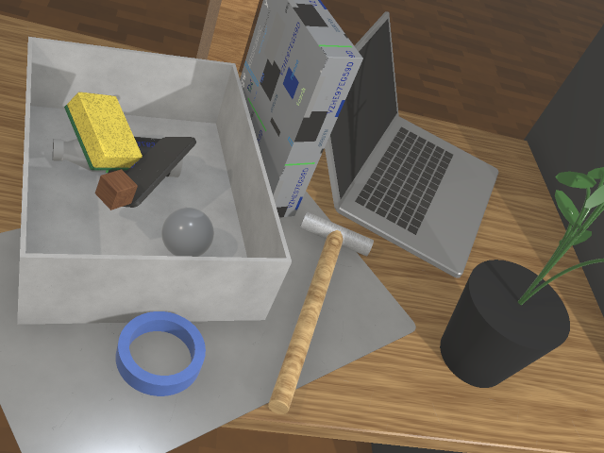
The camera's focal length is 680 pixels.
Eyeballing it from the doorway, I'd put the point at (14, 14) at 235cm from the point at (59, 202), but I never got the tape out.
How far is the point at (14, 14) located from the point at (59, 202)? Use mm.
Around 2182mm.
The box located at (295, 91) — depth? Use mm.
Around 902mm.
